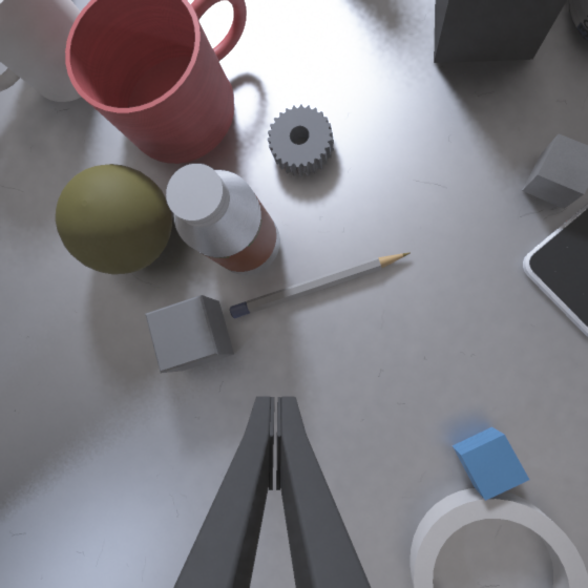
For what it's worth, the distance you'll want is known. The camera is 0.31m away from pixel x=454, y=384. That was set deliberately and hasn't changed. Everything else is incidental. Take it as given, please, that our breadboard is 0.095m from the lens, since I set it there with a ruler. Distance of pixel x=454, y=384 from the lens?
0.31m
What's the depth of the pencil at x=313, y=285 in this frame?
0.323m
